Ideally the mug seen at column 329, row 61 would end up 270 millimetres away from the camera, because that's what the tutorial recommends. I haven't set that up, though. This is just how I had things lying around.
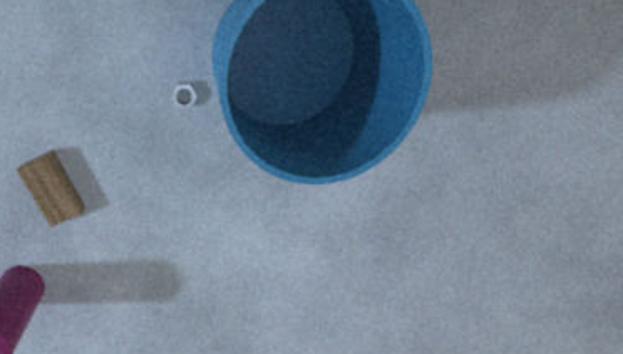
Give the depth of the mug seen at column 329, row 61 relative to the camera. 324 millimetres
